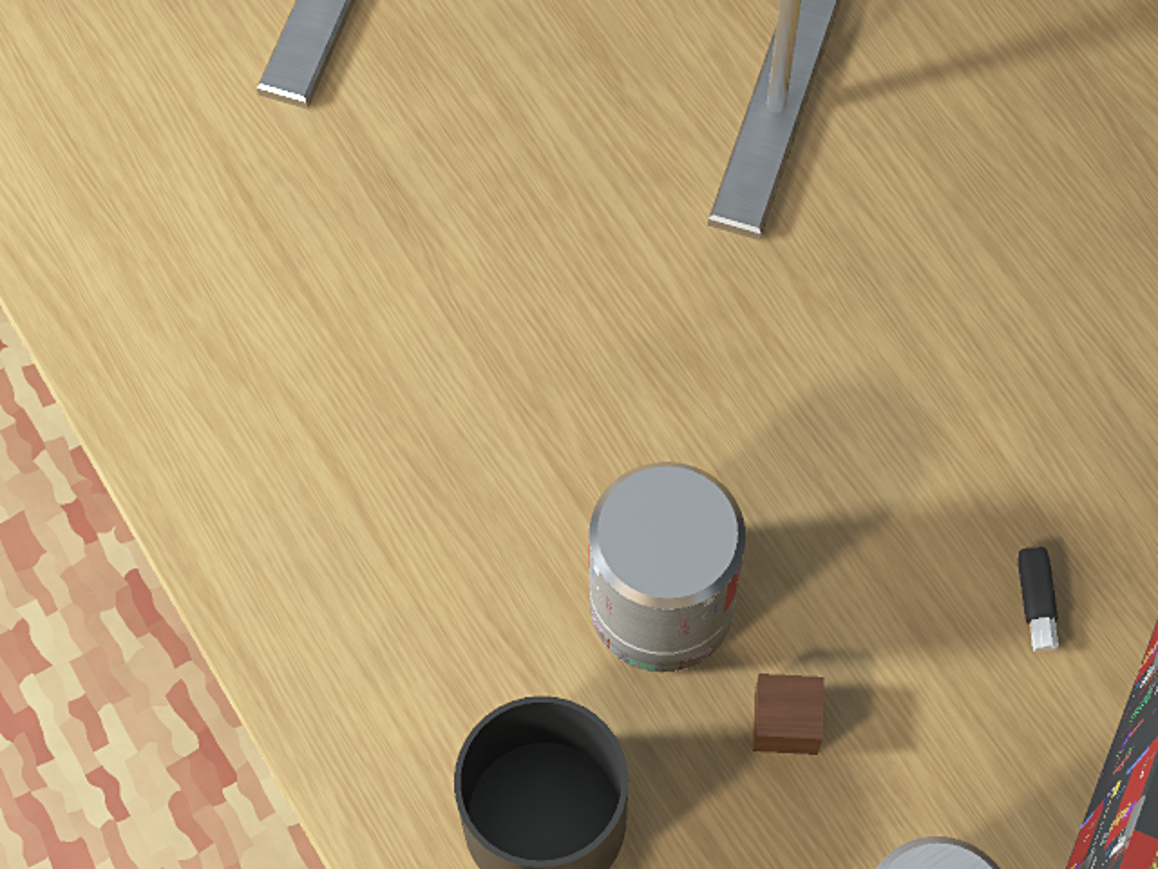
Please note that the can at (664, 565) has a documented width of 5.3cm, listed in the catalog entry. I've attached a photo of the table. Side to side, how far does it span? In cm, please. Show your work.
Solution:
Actual size ≈ 5.3 cm (from the question)
No estimate is needed, so the answer is 5.3 cm.
